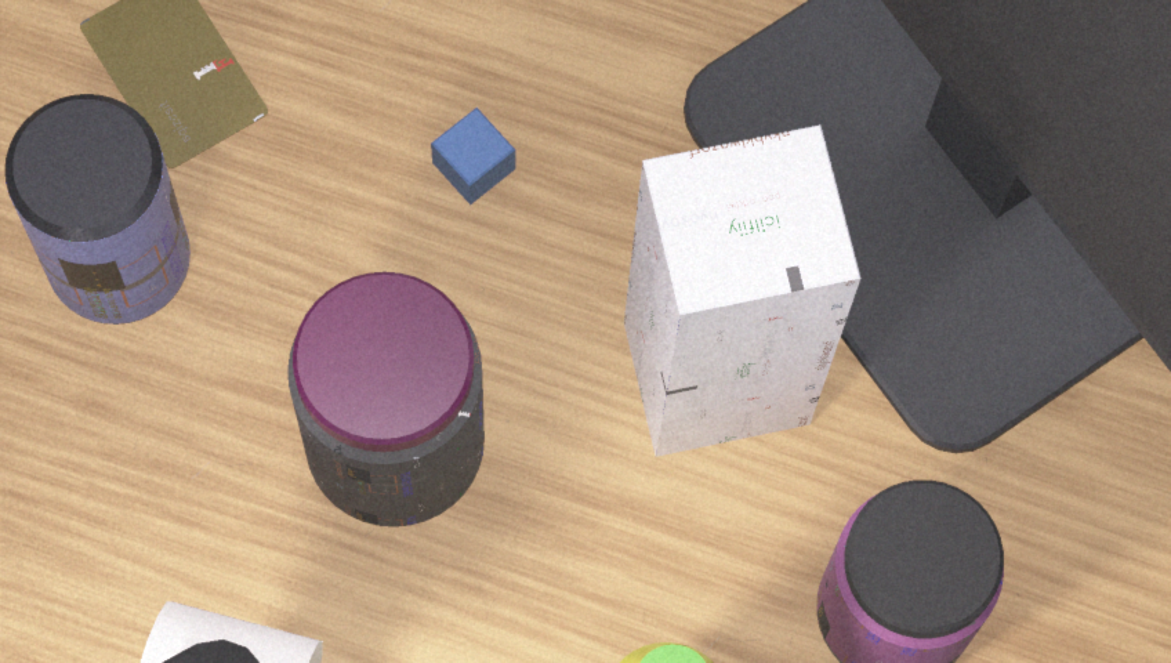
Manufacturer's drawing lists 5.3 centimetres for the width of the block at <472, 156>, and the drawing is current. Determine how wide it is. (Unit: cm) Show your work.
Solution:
Physical size ≈ 5.3 cm (given)
Answer: 5.3 cm
